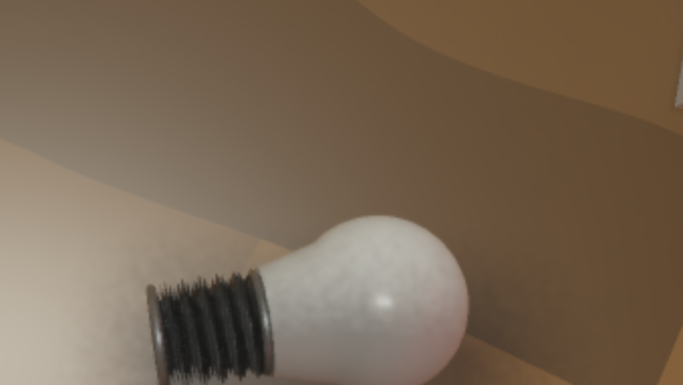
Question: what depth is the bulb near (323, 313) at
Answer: 6.2 inches

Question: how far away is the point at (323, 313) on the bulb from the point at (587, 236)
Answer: 2.3 inches

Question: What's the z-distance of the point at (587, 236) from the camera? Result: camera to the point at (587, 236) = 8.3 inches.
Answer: 8.3 inches

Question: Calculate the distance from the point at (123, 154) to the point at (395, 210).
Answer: 2 inches

